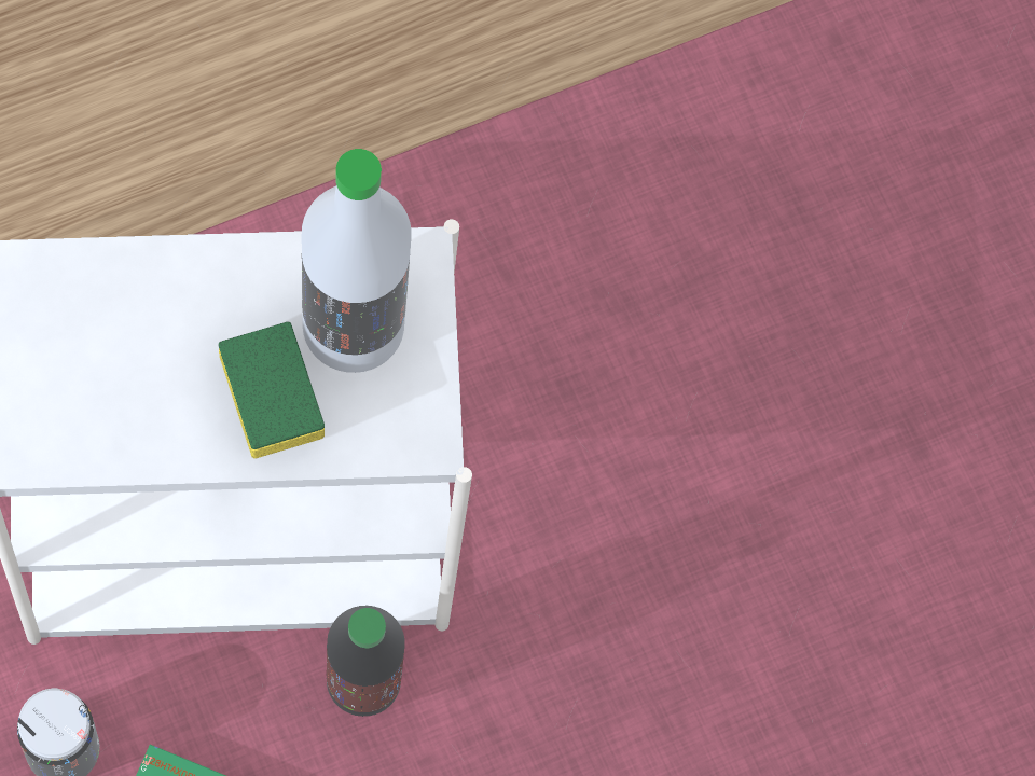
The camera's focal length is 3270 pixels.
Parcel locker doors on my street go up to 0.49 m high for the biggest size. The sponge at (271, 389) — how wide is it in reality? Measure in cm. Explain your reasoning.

Distance from the camera ≈ 238.8 cm
Endpoints: (234, 402), (308, 377)
Size in pixels = √((308 − 234)² + (402 − 377)²) = 78 px
Physical size = distance from the camera × size in pixels / focal length = 238.8 × 78 / 3270 = 5.7 cm
